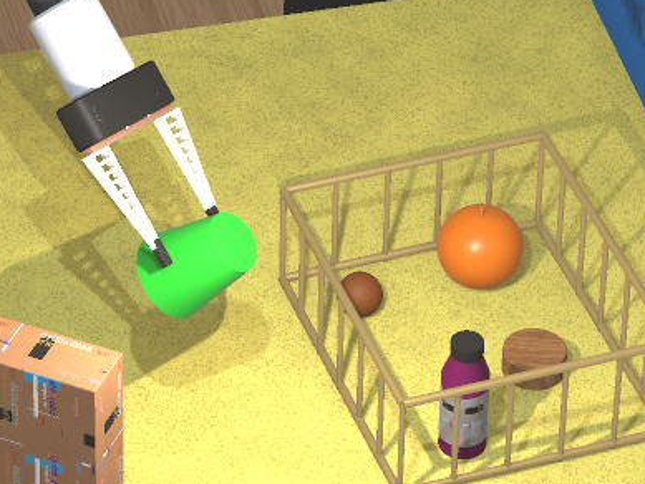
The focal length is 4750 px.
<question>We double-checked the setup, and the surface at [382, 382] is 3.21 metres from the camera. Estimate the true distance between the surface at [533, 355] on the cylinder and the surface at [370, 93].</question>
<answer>About 0.34 metres.</answer>
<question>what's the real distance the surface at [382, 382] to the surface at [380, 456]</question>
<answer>About 0.07 metres.</answer>
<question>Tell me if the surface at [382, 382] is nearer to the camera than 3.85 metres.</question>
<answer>Yes.</answer>
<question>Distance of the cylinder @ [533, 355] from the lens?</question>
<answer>About 3.32 metres.</answer>
